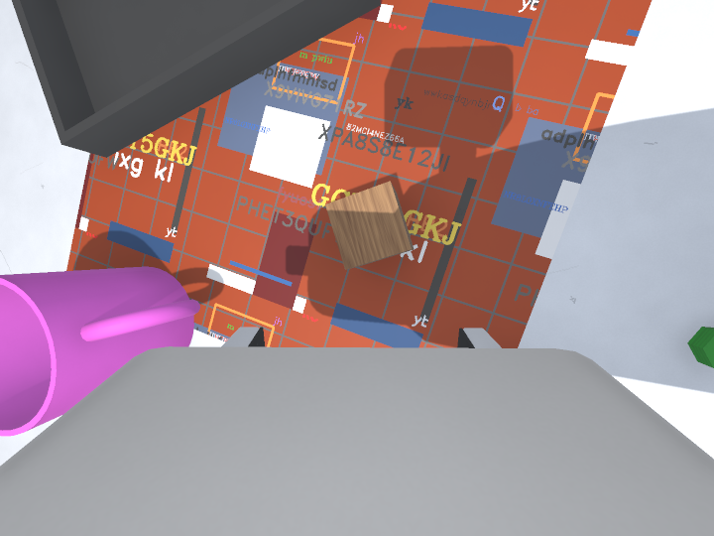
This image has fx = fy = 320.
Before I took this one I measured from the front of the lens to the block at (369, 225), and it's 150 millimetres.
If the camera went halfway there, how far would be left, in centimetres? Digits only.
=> 7.5
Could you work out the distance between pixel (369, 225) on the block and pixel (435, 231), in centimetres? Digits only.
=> 4.6
